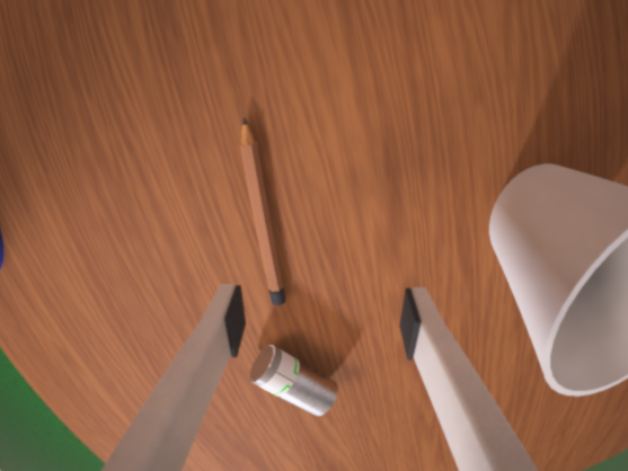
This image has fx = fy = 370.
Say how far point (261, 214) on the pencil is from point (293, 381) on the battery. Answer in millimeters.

~100 millimetres

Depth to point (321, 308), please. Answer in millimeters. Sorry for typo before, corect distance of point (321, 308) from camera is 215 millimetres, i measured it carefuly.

215 millimetres

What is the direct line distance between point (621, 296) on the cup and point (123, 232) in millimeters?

~275 millimetres

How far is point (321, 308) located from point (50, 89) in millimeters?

~200 millimetres

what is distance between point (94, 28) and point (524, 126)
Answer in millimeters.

~223 millimetres

